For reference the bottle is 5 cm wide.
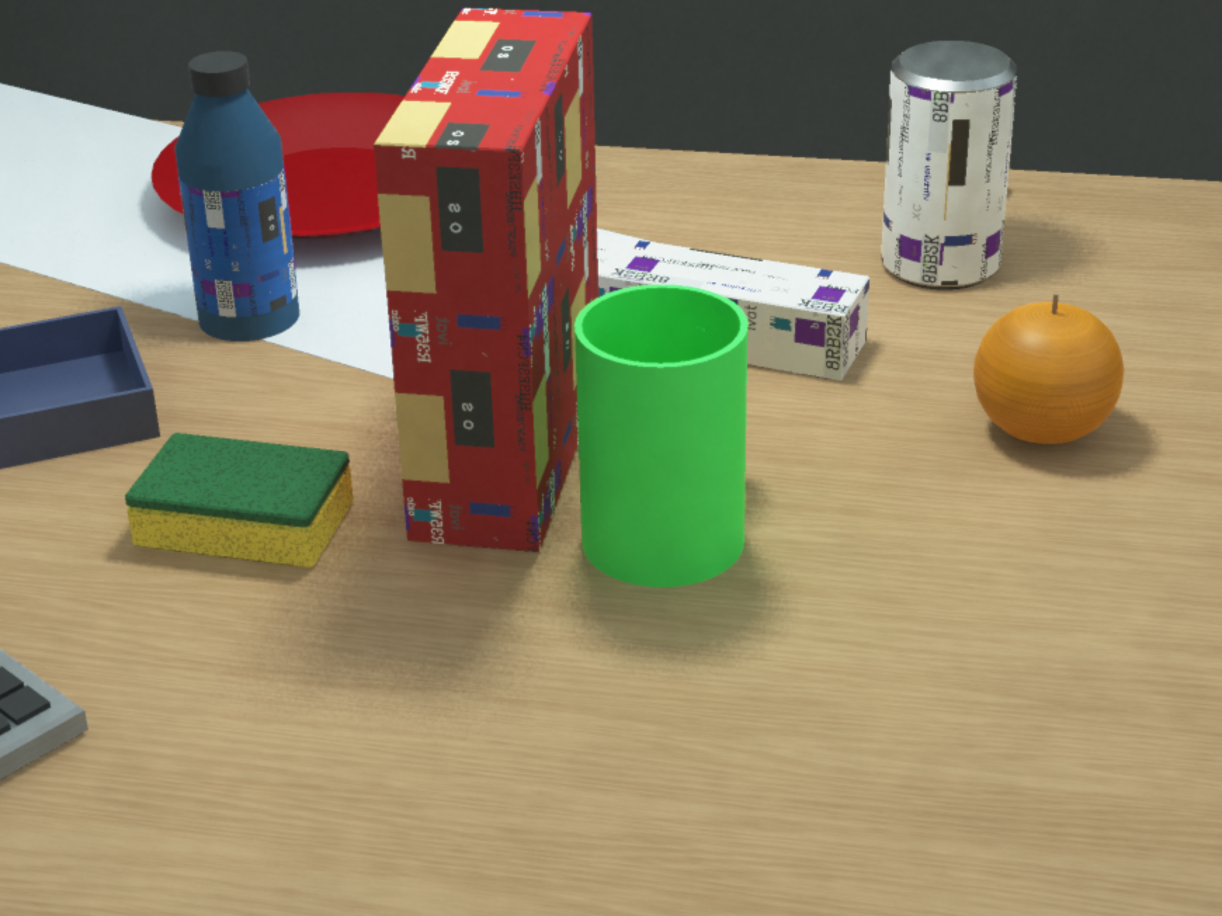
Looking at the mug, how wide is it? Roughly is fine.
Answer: About 7 cm
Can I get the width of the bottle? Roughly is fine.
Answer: 5 cm
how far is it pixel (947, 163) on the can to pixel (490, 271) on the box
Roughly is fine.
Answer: About 31 cm
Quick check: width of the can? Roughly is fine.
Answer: About 6 cm
